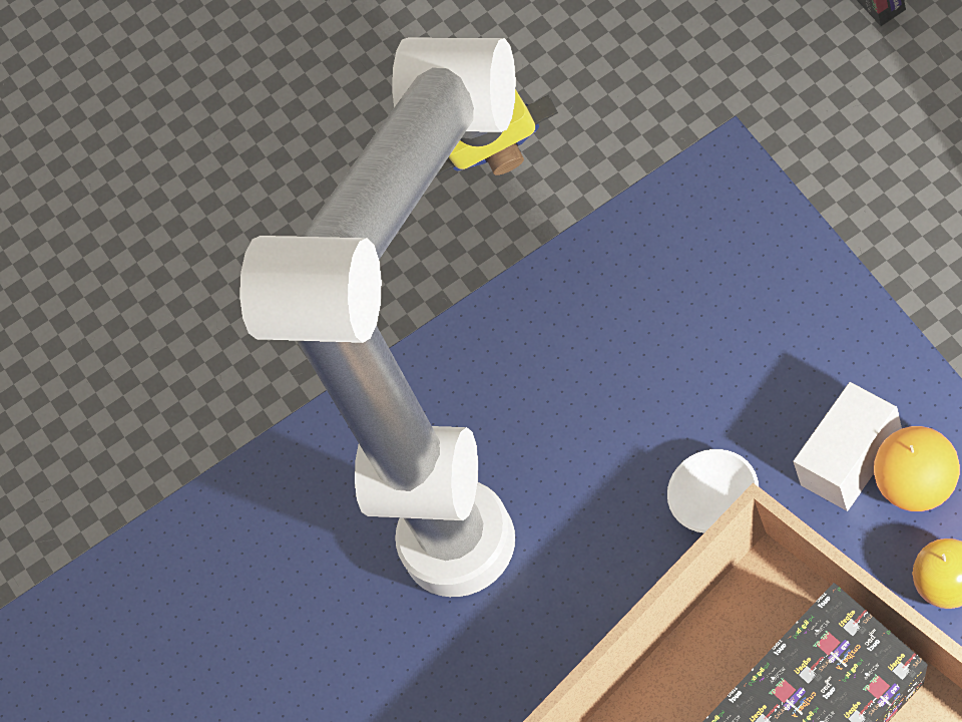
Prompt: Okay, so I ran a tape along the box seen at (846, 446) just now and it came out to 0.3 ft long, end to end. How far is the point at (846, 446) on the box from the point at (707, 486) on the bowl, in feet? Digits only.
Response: 0.4

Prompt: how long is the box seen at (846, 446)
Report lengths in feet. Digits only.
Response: 0.3

